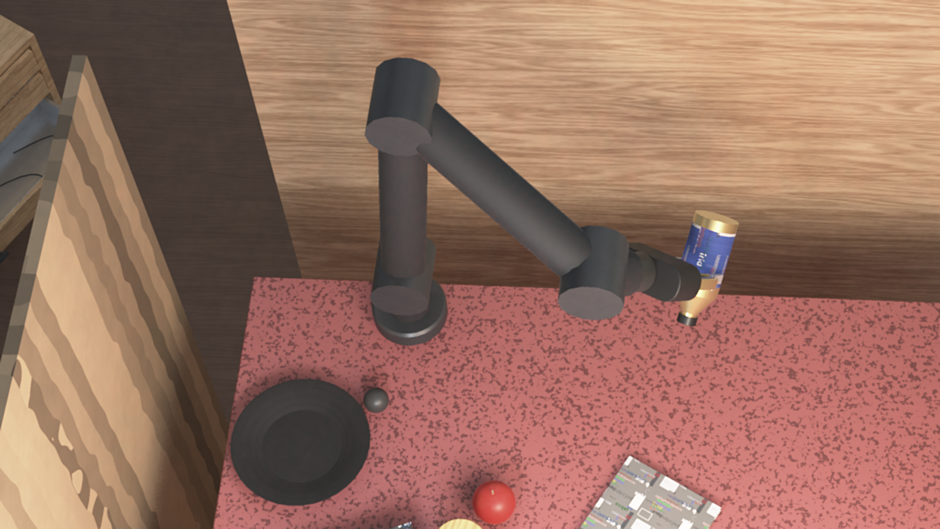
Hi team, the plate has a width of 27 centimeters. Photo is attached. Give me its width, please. 27 centimeters
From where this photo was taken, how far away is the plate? 376 centimeters
